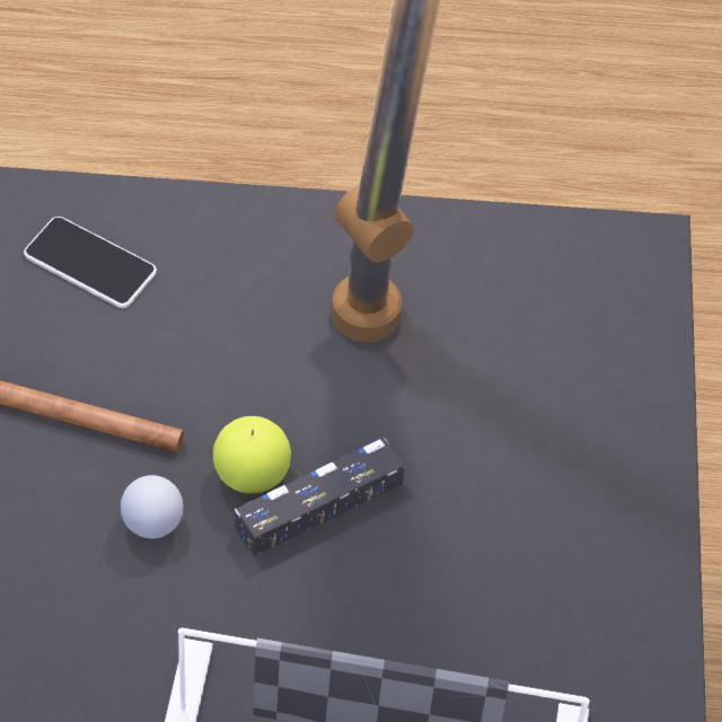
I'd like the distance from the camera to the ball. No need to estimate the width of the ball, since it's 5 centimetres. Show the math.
Real size = 5.0 cm (as stated)
Opposite edges: (121, 506), (182, 506)
Apparent size = 182 - 121 = 61 px
Focal length ≈ 2380 px
Distance from the camera = focal length · real size / apparent size = 2380 · 5.0 / 61 = 195.1 cm
